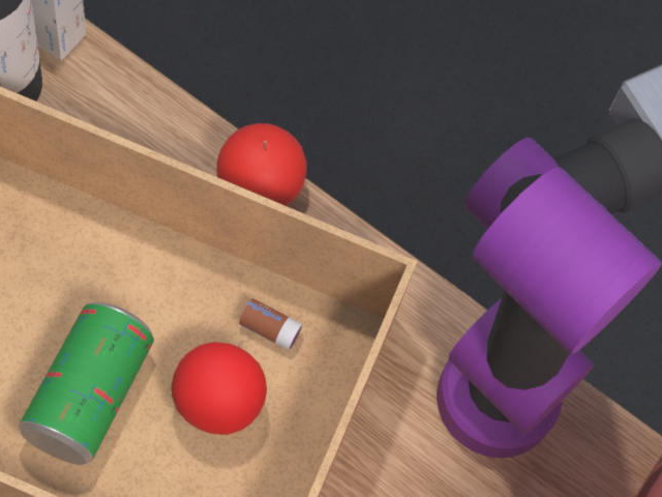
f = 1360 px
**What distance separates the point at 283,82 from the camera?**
2382 millimeters

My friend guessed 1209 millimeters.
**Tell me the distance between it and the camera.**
2382 millimeters

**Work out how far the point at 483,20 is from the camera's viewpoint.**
2490 millimeters

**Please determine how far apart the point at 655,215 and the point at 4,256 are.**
1427 millimeters

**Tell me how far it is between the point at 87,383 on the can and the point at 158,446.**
93 millimeters

